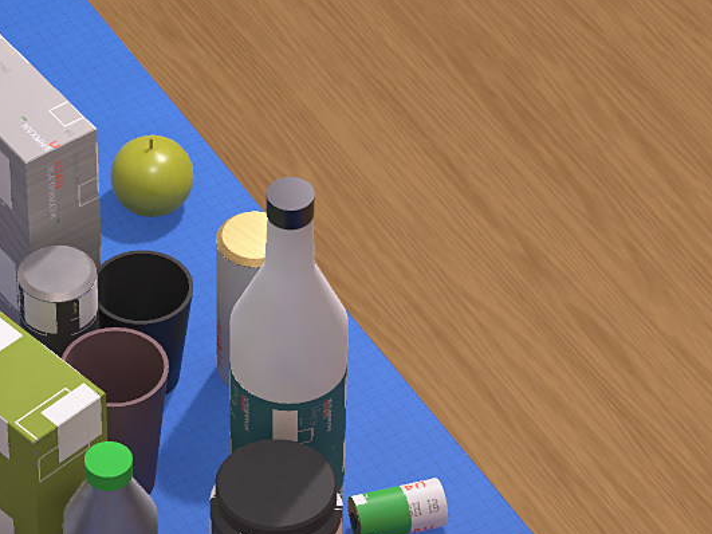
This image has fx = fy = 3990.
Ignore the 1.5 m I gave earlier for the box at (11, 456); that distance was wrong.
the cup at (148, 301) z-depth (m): 2.77
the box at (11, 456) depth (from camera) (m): 2.52
